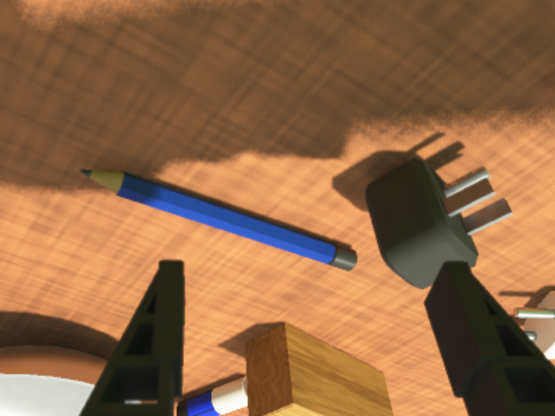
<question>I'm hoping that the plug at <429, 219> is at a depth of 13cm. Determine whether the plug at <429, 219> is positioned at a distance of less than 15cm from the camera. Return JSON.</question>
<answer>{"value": false}</answer>
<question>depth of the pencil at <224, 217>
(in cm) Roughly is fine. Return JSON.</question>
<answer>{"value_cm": 20}</answer>
